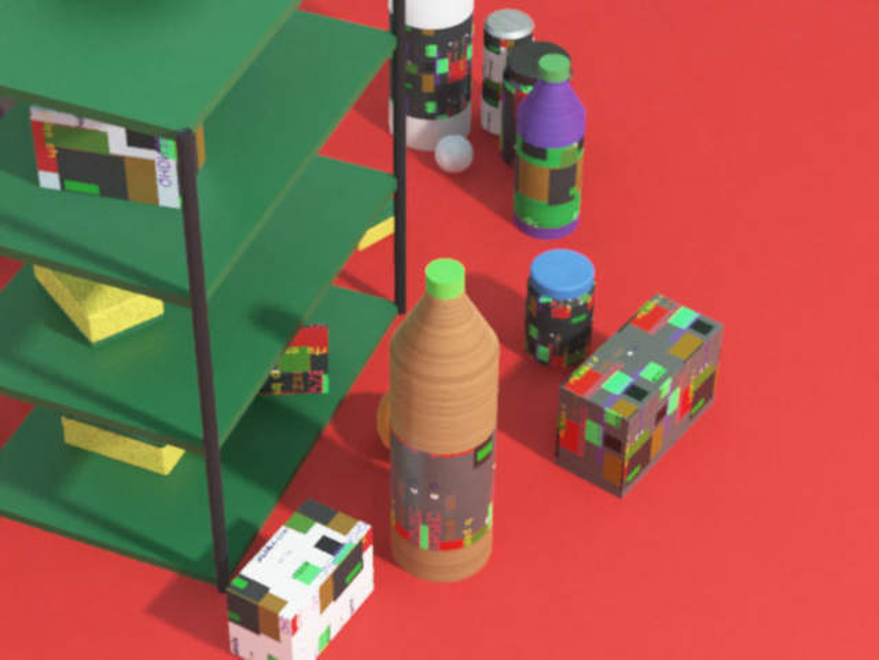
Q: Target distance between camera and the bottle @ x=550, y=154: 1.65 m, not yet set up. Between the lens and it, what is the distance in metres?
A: The bottle @ x=550, y=154 sits 2.08 m from the camera.
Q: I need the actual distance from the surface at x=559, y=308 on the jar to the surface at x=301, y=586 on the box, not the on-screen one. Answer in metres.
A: Taking depth into account, the surface at x=559, y=308 on the jar and the surface at x=301, y=586 on the box are 0.41 m apart.
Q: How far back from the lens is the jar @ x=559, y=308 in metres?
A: In camera coordinates, the jar @ x=559, y=308 has a depth of 1.95 m.
